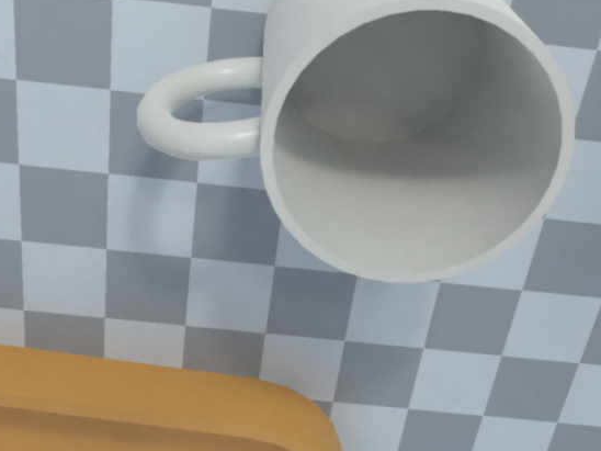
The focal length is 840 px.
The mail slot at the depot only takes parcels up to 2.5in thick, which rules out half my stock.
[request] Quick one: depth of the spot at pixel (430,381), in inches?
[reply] 14.2
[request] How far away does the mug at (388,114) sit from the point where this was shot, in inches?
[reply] 11.7
